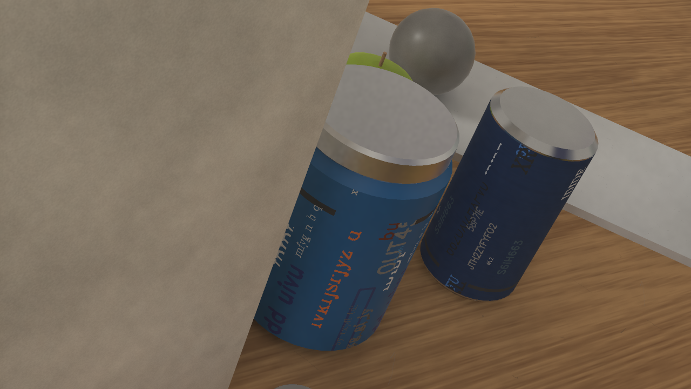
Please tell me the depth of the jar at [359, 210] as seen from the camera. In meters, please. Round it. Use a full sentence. Measured from the camera, the jar at [359, 210] is 0.44 meters away.
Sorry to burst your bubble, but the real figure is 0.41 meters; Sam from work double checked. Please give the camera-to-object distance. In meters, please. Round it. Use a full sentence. The depth of the jar at [359, 210] is 0.41 meters.
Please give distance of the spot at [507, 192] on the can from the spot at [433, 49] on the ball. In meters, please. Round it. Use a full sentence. The Euclidean distance from the spot at [507, 192] on the can to the spot at [433, 49] on the ball measures 0.19 meters.
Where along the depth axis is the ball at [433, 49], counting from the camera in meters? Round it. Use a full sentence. The distance between the lens and the ball at [433, 49] is 0.65 meters.
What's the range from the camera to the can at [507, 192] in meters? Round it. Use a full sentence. The z-distance from the camera to the can at [507, 192] is 0.49 meters.
